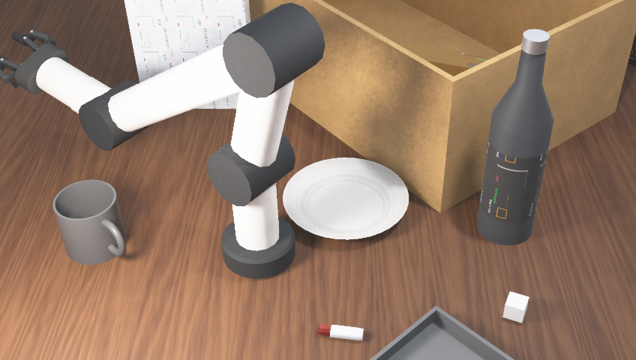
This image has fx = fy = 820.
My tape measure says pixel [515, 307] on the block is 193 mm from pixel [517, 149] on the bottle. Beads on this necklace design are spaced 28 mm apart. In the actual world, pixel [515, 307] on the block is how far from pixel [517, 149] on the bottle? 193 mm
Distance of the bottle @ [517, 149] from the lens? about 1010 mm
